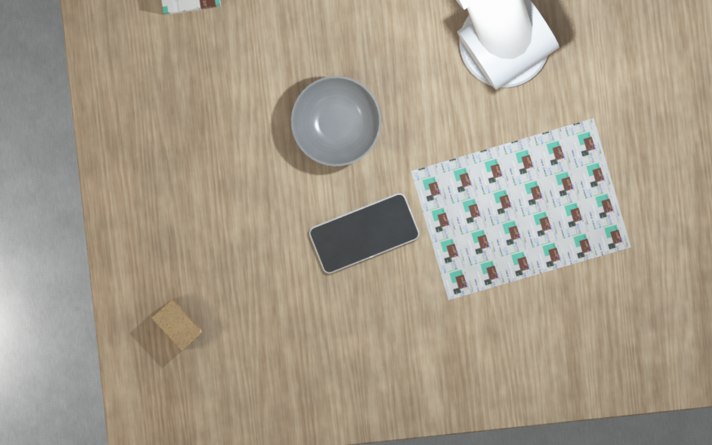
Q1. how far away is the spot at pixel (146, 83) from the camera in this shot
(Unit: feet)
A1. 14.8

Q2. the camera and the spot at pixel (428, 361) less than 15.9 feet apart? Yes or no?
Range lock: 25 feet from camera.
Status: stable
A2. No.

